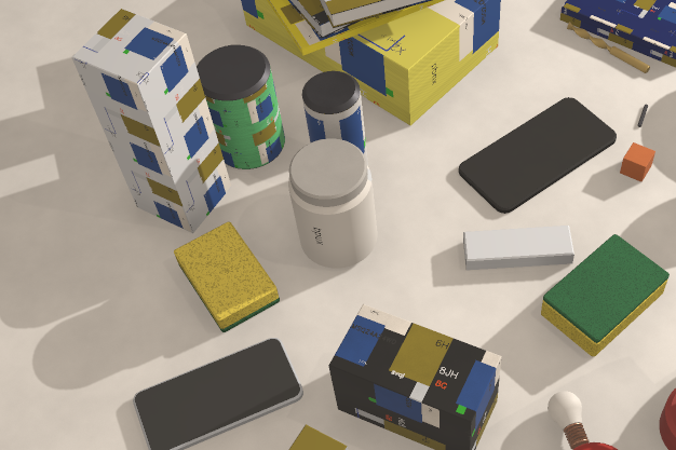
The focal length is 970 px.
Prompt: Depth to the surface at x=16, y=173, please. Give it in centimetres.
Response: ~104.1 cm

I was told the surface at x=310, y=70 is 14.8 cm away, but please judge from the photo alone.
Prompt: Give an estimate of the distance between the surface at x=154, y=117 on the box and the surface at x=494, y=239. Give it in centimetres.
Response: ~32.9 cm

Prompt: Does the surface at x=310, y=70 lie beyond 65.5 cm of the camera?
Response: Yes

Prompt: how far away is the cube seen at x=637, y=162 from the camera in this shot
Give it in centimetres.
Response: ~94.4 cm

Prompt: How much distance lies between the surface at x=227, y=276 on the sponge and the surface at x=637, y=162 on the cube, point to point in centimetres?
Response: ~41.4 cm

